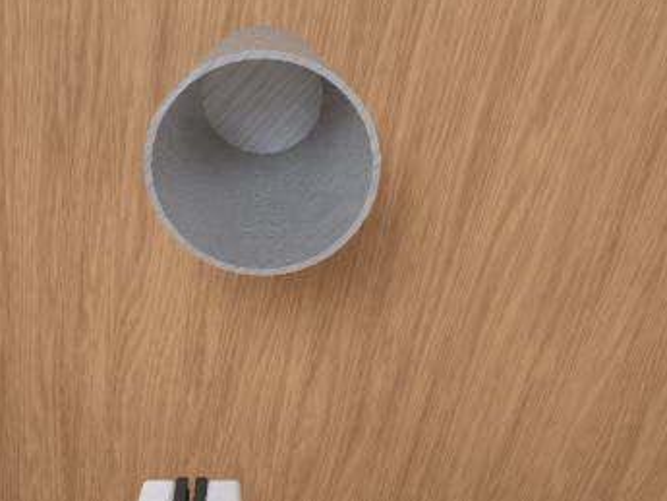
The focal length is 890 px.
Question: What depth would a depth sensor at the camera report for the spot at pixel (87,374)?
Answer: Looks like 19.9 in.

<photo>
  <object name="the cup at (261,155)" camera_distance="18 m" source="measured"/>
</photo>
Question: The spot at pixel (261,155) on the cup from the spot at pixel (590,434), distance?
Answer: roughly 10.6 in

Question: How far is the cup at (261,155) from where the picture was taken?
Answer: About 17.7 in, going by the photo. Is 18 m a typo?

